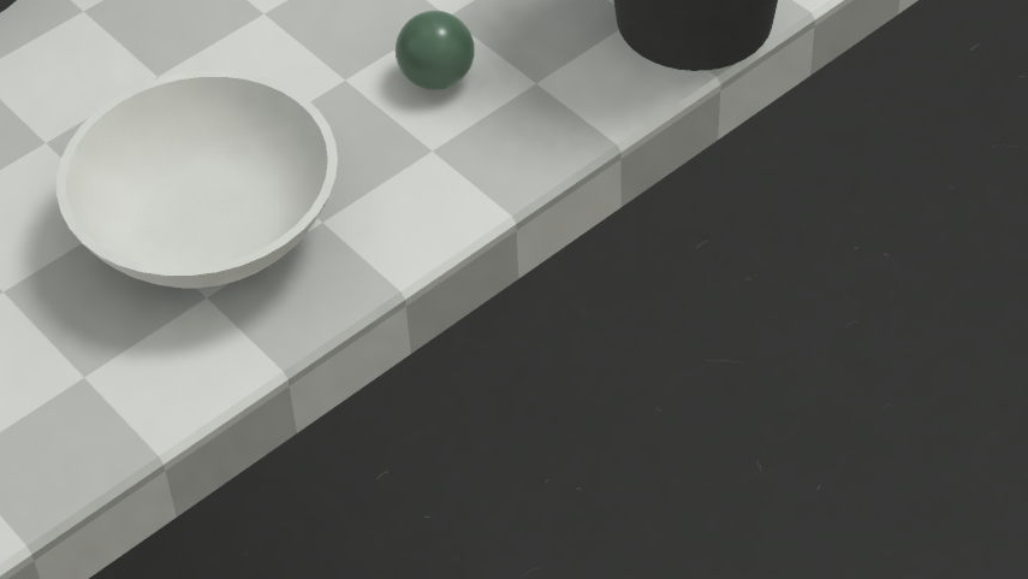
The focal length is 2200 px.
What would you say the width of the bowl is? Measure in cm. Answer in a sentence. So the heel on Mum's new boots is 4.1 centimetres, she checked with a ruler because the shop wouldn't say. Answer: The bowl has a width of 8.5 centimetres.
